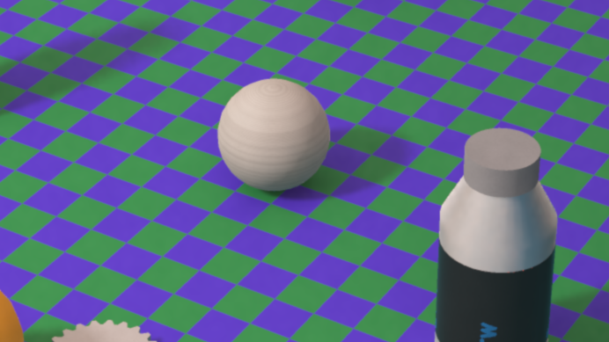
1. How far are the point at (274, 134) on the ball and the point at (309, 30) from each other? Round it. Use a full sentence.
The segment joining the point at (274, 134) on the ball and the point at (309, 30) has a length of 17 cm.
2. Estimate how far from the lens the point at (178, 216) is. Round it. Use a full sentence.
The camera sees the point at (178, 216) at a depth of 94 cm.
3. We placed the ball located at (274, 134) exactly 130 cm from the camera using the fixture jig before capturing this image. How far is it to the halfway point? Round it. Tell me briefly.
Going by the figure you gave, it's 65 cm.
